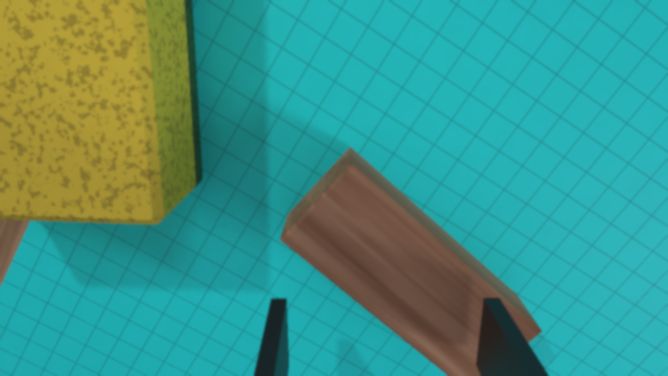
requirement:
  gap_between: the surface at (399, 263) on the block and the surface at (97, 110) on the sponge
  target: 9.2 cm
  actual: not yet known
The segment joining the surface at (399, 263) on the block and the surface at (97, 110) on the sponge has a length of 8.3 cm.
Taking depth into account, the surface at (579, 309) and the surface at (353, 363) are 7.8 cm apart.
